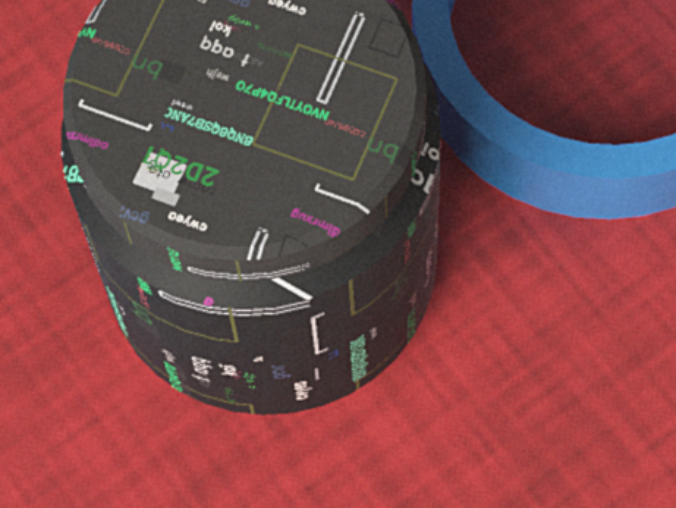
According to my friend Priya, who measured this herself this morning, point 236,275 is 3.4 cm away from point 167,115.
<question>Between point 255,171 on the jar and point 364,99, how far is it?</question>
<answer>Straight line: 2.6 cm.</answer>
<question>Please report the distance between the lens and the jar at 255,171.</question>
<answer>The depth is 41.3 cm.</answer>
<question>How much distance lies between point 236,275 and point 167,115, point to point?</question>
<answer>3.4 cm</answer>
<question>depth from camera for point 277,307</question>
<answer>That's 42.4 cm.</answer>
